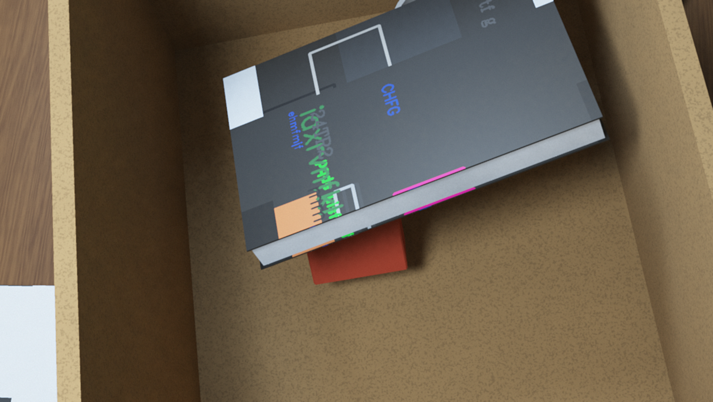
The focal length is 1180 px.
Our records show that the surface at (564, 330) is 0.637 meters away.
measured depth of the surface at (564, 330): 0.637 meters
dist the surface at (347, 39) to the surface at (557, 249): 0.164 meters
